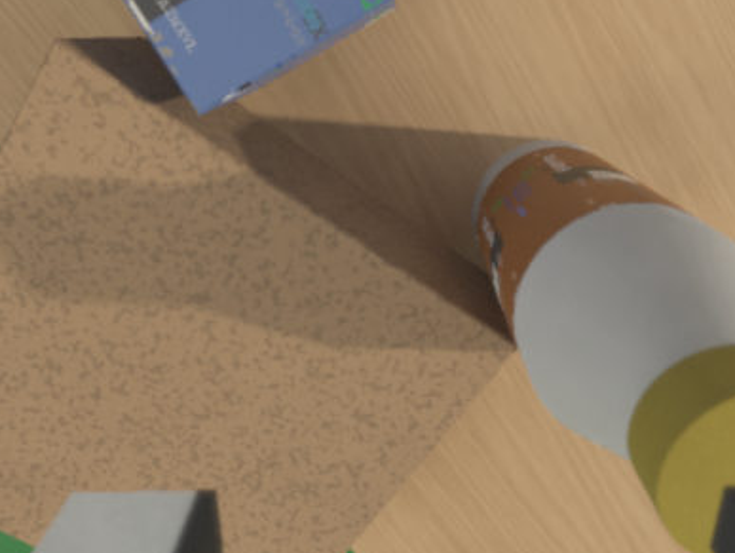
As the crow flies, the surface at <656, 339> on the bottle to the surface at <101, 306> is 6in.
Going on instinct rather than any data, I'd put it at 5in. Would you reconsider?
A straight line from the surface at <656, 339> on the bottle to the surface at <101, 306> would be 6in long.
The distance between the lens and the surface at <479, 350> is 7in.
